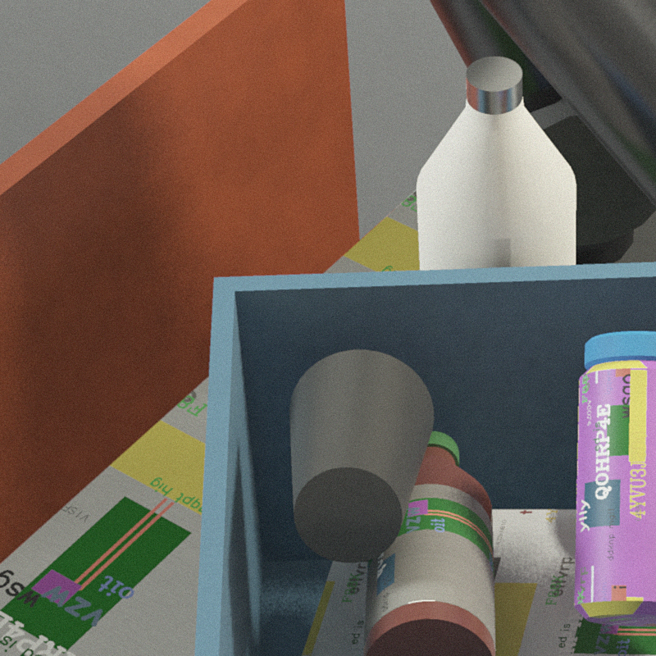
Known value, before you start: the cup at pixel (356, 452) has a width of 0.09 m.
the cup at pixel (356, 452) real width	0.09 m
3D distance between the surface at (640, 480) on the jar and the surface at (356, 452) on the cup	0.18 m
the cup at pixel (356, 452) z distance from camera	1.83 m
